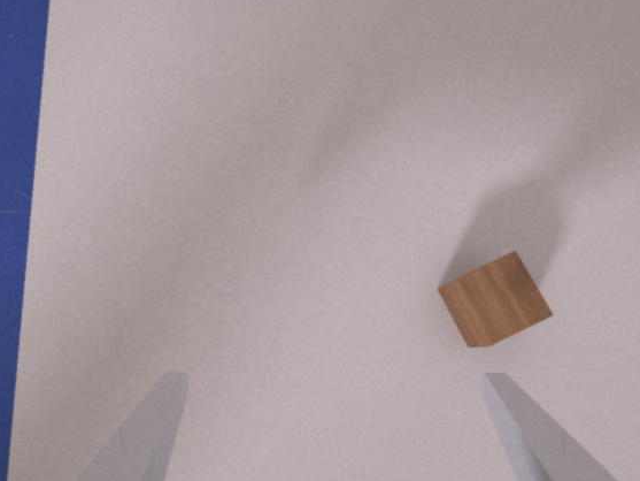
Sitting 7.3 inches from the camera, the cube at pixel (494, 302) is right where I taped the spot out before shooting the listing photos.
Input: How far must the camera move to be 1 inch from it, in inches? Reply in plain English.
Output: It works out to 6.3 inches.
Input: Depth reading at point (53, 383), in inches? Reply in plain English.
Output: 8.1 inches.
